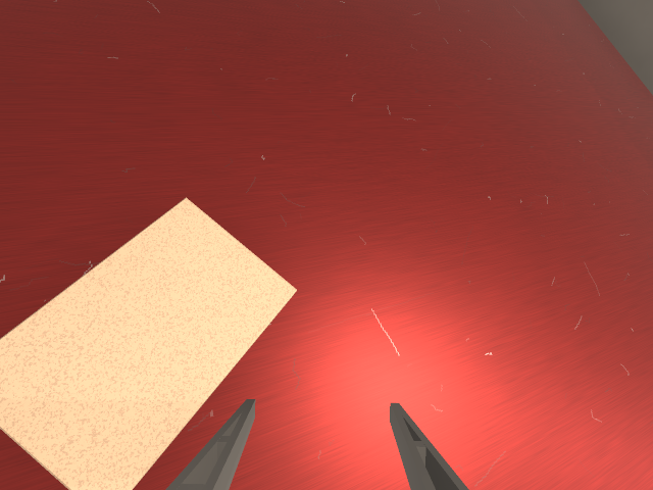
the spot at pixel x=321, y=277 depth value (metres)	0.177
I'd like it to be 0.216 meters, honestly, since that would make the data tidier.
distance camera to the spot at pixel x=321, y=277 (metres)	0.177
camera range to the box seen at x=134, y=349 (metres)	0.116
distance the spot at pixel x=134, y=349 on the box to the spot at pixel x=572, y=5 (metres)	0.744
